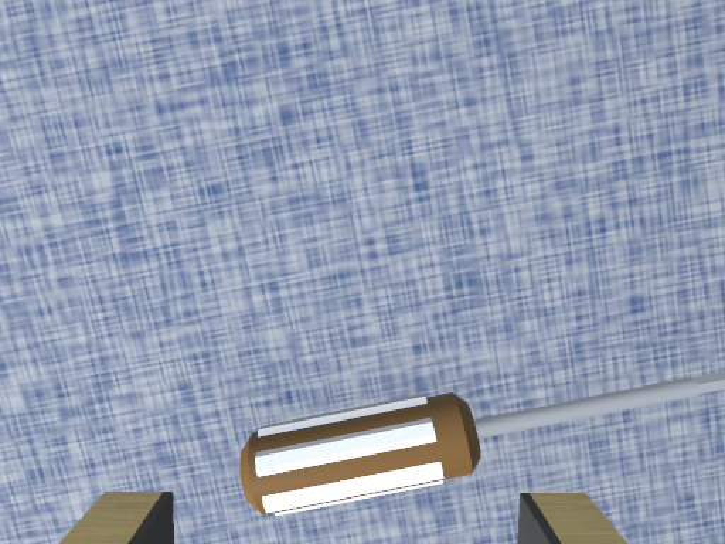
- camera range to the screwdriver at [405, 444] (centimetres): 12.4
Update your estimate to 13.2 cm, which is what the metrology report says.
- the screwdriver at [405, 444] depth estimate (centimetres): 13.2
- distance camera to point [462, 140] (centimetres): 14.3
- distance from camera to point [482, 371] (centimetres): 15.2
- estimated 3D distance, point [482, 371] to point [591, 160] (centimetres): 6.5
